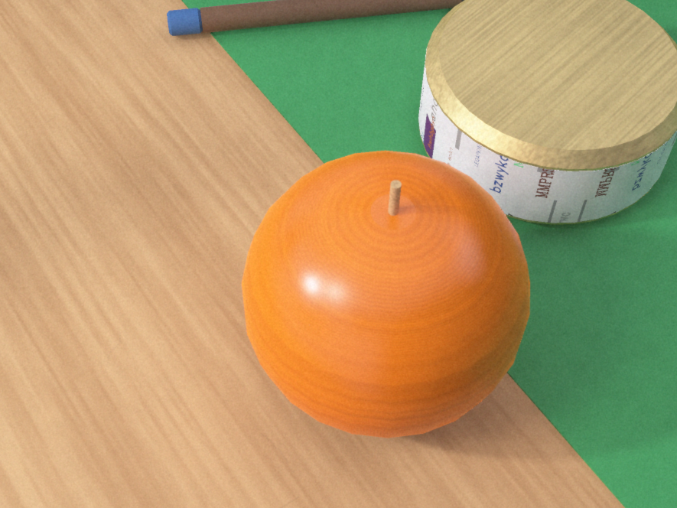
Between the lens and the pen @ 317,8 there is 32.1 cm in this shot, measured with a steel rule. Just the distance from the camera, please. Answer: 32.1 cm
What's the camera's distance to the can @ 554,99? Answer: 26.7 cm
